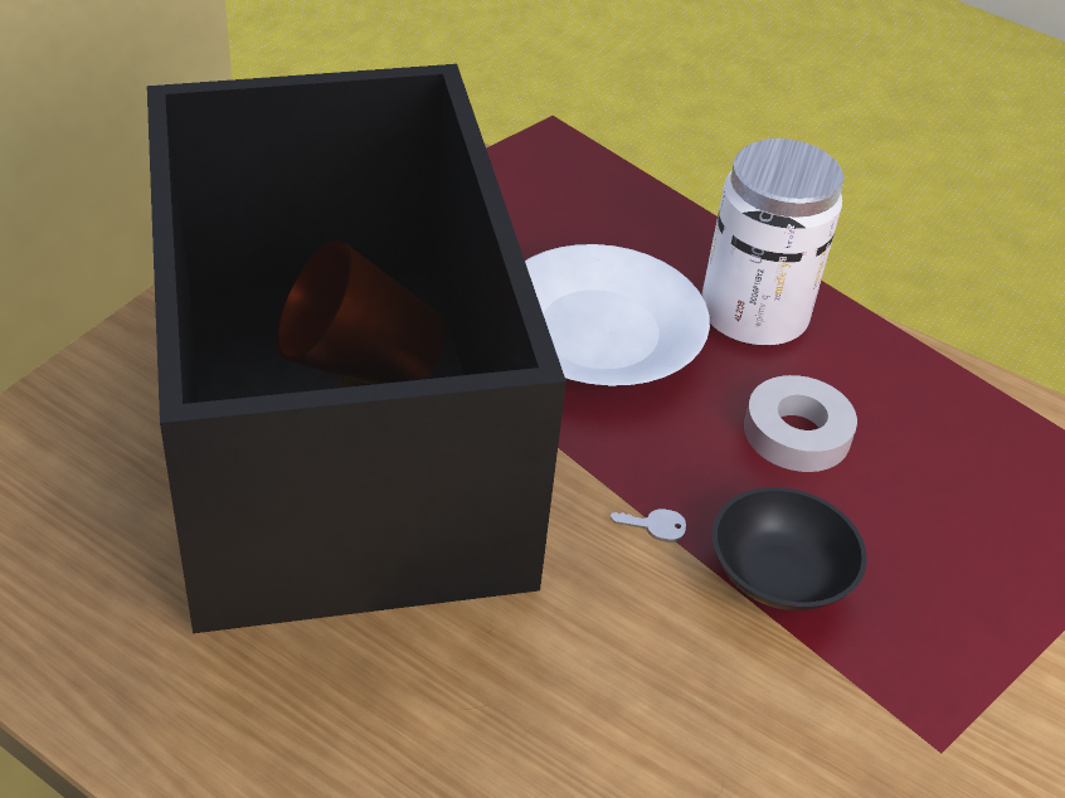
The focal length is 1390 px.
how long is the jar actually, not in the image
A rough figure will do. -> 6 inches
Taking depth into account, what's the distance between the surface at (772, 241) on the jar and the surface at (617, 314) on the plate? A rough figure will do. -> 5 inches
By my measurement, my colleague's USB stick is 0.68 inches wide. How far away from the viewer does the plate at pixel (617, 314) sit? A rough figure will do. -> 39 inches
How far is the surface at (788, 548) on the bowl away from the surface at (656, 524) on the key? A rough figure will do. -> 3 inches
